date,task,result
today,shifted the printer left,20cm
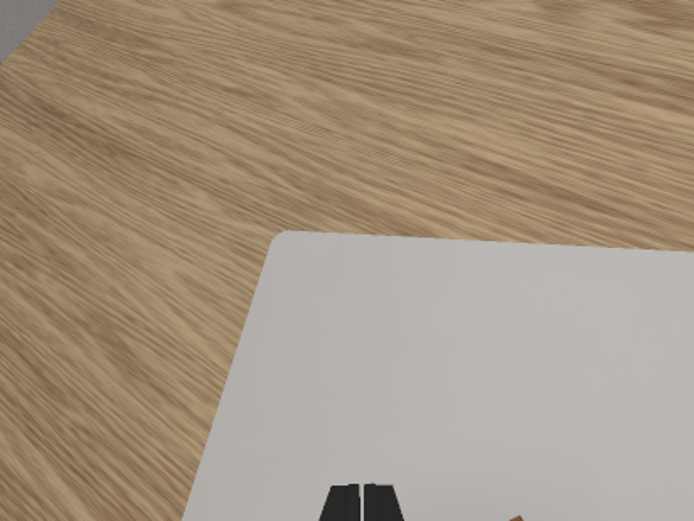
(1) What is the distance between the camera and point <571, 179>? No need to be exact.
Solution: 26cm
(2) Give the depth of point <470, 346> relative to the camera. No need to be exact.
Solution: 23cm
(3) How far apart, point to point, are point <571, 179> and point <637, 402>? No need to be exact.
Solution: 11cm
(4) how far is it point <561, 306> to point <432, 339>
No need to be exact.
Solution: 6cm
